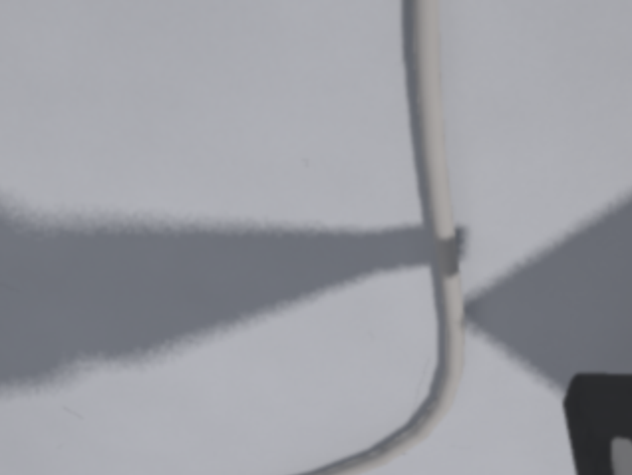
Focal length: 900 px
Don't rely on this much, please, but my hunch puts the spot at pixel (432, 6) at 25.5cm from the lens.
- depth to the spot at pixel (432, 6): 12.1cm.
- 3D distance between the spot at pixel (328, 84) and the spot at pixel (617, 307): 7.1cm.
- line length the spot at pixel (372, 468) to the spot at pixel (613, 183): 8.6cm.
